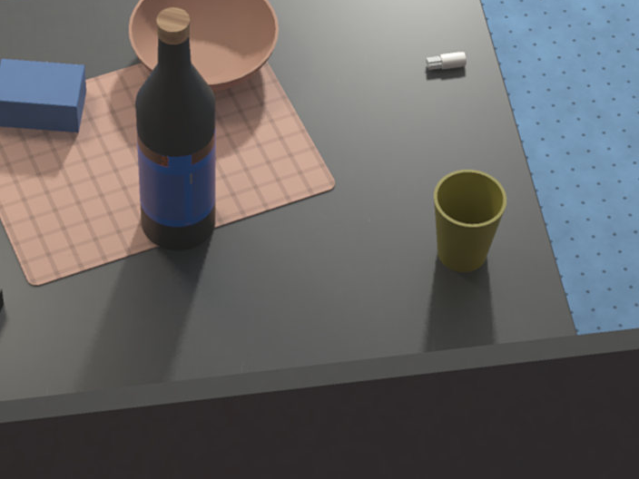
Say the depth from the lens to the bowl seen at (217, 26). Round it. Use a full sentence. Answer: Relative to the camera, the bowl seen at (217, 26) sits at a depth of 2.3 metres.
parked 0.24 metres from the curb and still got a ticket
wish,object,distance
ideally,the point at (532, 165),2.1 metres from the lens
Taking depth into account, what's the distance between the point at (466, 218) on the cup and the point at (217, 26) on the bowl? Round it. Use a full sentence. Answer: A string stretched from the point at (466, 218) on the cup to the point at (217, 26) on the bowl would measure 0.4 metres.
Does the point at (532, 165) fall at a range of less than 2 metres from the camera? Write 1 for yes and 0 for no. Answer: 0
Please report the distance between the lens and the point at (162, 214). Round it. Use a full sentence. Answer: The distance from the camera to the point at (162, 214) is 2.1 metres.
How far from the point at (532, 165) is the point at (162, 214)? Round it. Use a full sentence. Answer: The distance from the point at (162, 214) to the point at (532, 165) is 1 metre.
